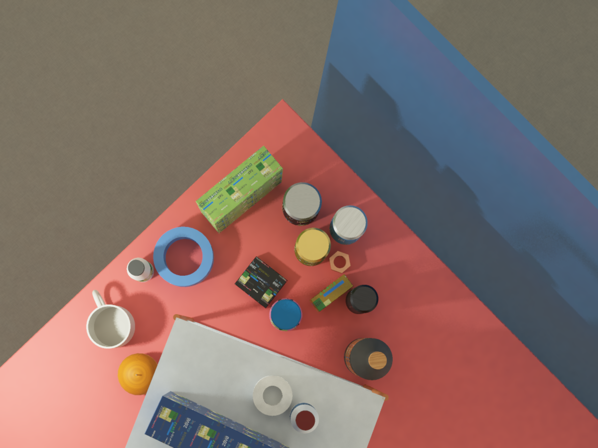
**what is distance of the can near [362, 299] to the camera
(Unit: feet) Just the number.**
7

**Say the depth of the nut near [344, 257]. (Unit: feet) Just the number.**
7.4

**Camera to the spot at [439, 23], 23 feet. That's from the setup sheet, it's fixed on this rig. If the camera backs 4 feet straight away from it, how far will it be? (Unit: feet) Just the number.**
27

